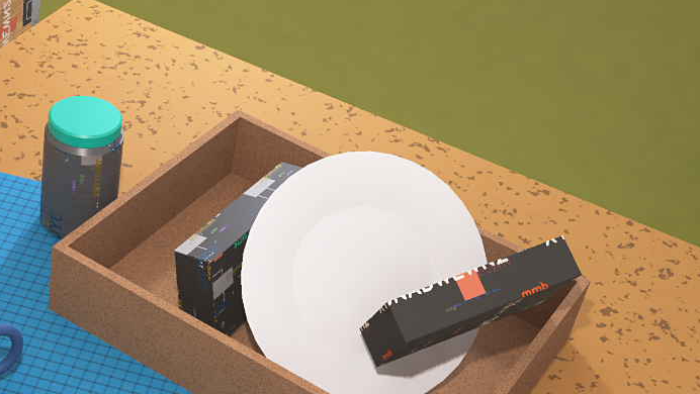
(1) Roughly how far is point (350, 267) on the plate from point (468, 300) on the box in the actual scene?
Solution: My estimate is 13.4 centimetres.
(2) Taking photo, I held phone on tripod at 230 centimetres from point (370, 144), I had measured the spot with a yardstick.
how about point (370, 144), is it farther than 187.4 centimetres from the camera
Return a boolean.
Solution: true
